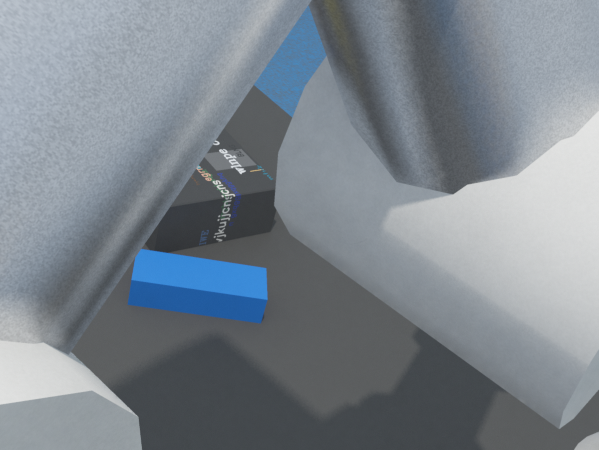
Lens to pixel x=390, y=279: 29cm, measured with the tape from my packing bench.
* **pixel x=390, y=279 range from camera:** 29cm
